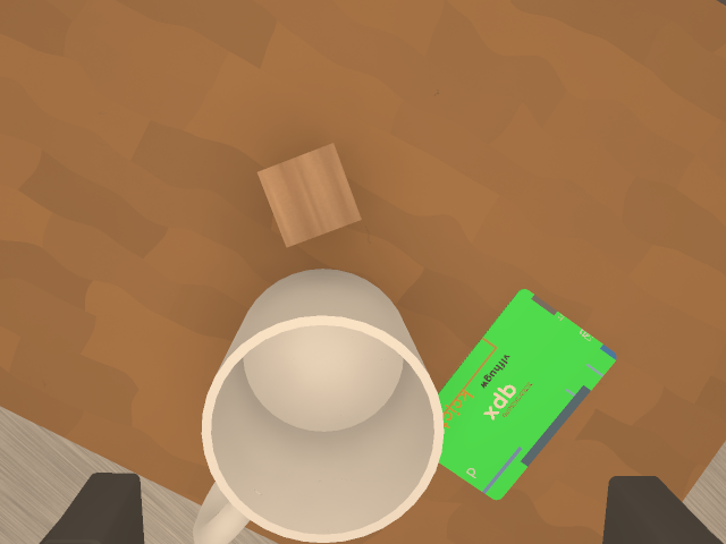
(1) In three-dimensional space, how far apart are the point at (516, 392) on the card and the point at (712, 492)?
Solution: 4.1 in
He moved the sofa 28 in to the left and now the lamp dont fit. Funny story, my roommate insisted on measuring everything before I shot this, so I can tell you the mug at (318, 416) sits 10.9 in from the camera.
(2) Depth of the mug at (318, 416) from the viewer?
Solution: 10.9 in
